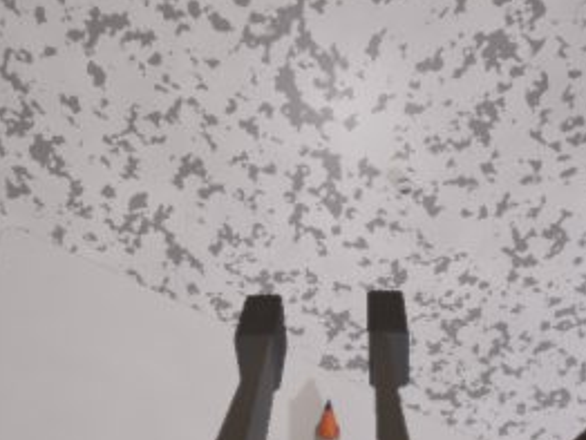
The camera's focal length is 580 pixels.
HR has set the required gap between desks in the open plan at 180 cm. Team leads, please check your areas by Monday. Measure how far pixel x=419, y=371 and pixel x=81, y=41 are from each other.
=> 29.1 cm
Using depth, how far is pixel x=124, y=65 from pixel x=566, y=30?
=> 22.9 cm
